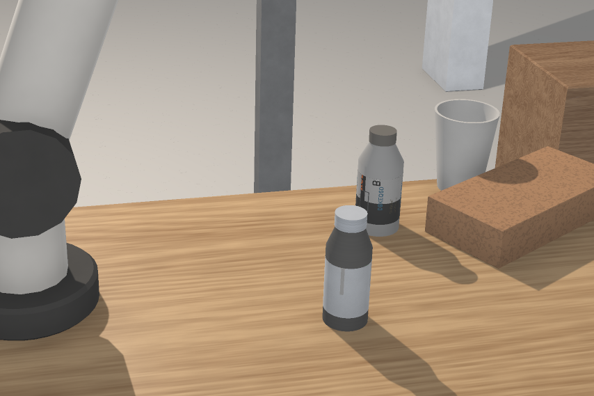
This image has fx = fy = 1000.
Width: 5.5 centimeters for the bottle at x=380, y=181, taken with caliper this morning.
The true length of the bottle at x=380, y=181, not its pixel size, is 14 centimeters.
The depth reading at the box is 121.6 centimeters.
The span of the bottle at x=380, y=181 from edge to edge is 5.5 centimeters.
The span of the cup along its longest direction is 11.2 centimeters.
